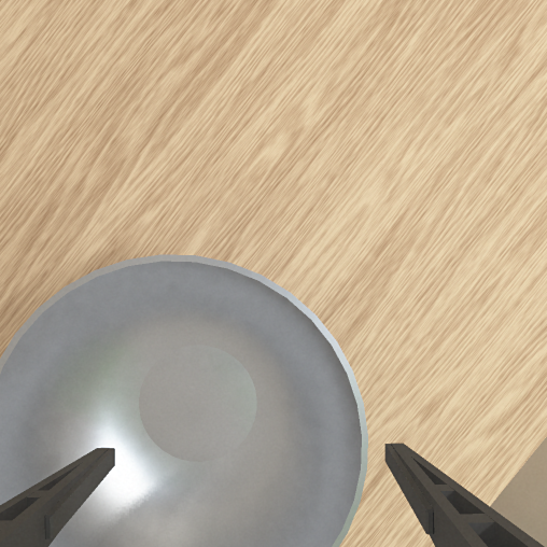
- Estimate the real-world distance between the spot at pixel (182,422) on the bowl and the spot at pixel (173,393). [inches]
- 0.7 inches
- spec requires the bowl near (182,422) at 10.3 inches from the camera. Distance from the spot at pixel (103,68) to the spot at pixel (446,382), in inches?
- 11.2 inches
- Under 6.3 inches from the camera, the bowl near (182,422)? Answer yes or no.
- no
